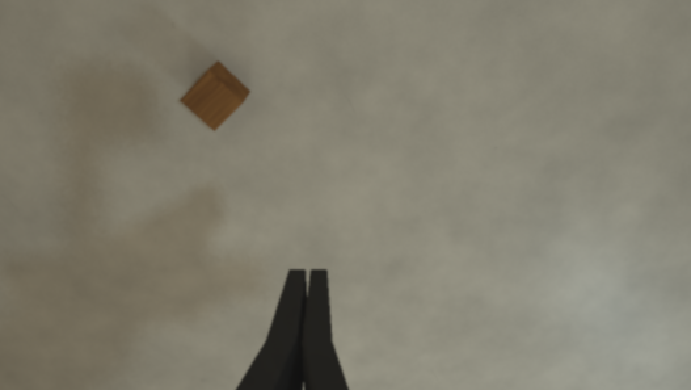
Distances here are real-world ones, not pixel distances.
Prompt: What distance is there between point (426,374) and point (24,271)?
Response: Approximately 29.7 centimetres.

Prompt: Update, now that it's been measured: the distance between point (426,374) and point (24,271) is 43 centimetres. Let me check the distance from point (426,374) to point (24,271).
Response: 43 centimetres

